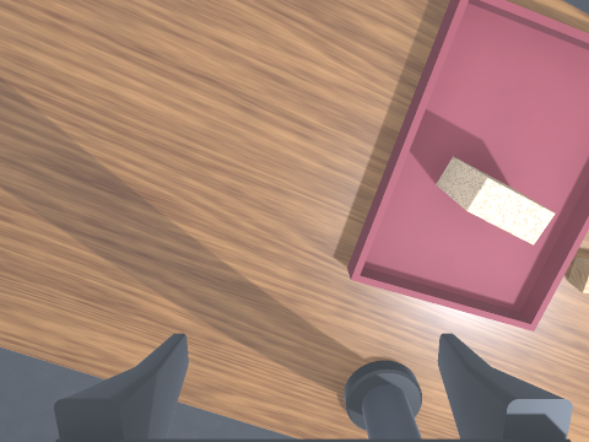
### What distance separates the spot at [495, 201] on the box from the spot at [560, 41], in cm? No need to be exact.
18 cm

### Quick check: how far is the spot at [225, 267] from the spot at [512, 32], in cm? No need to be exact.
36 cm

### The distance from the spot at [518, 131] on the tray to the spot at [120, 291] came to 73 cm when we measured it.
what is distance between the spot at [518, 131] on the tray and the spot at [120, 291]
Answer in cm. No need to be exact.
73 cm

